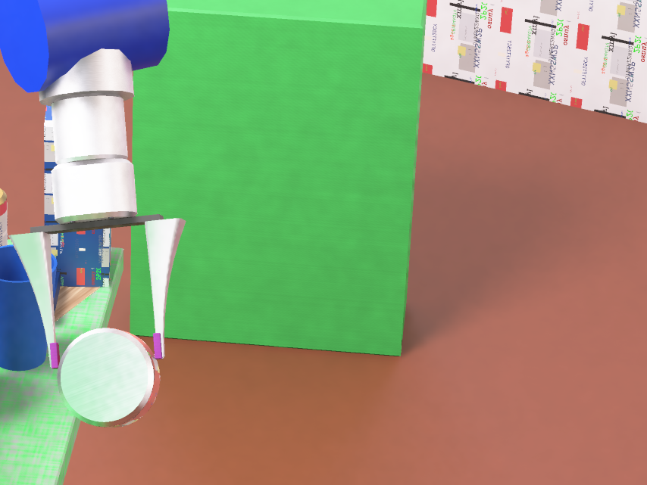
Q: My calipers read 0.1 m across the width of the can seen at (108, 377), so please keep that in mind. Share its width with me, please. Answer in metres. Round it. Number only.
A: 0.1
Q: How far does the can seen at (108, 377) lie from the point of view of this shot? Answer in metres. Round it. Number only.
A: 2.8
